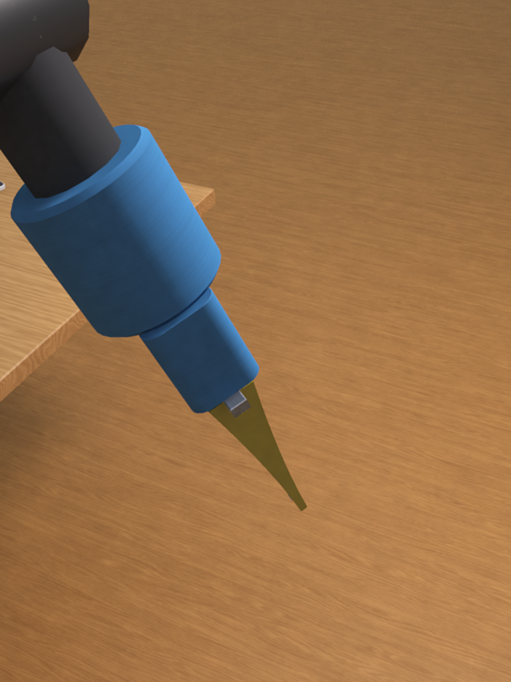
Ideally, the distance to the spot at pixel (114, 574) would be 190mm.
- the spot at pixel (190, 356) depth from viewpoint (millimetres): 381
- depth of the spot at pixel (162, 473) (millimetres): 1806
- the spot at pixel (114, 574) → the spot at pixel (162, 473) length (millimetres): 274
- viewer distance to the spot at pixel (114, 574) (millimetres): 1600
